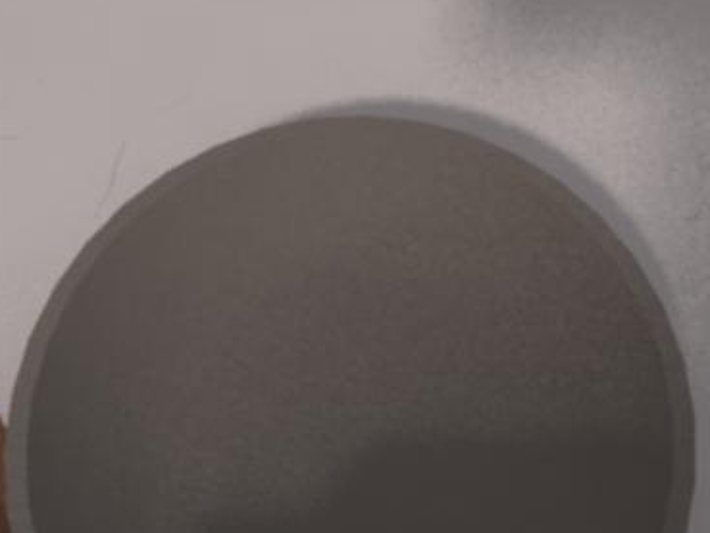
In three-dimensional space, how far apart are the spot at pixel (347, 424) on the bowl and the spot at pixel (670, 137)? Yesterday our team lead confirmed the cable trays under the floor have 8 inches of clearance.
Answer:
3.1 inches.
